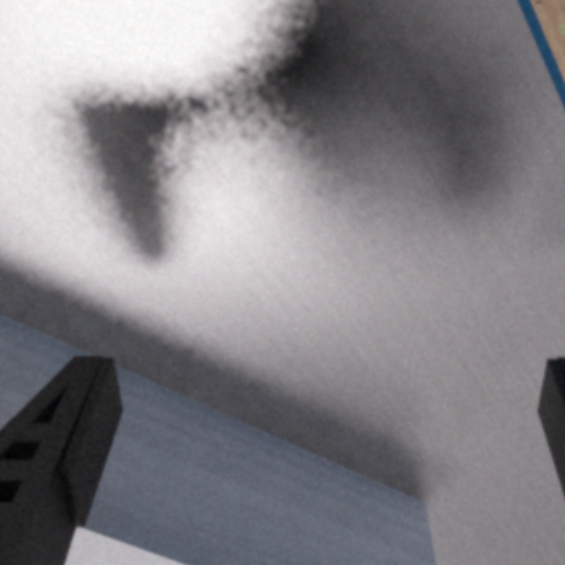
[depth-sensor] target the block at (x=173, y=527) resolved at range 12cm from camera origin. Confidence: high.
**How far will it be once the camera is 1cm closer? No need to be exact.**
That comes to 11cm.

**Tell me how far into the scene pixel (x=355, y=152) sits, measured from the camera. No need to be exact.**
The camera is 11cm from pixel (x=355, y=152).

